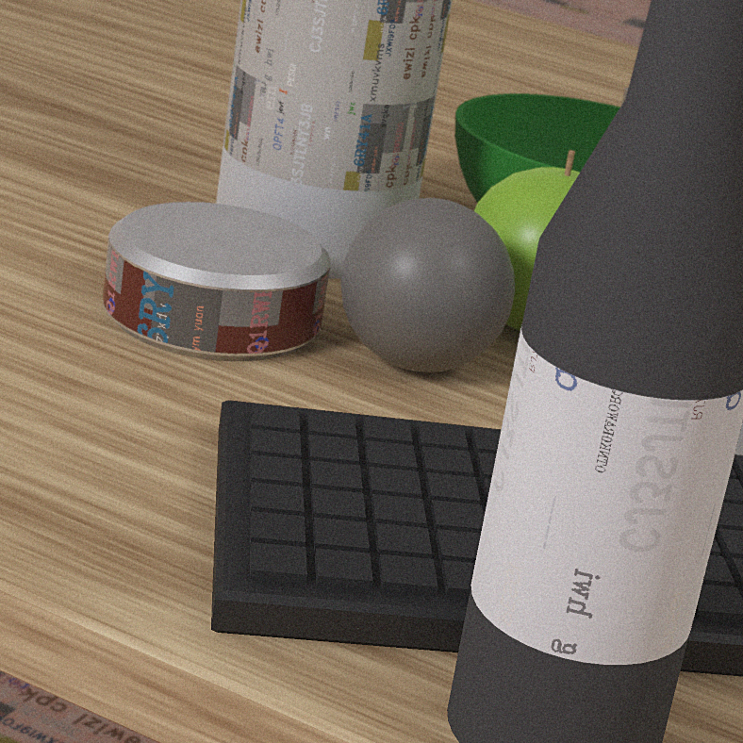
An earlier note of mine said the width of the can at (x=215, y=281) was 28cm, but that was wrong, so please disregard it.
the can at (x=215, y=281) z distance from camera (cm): 68.7
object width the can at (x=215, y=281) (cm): 8.2
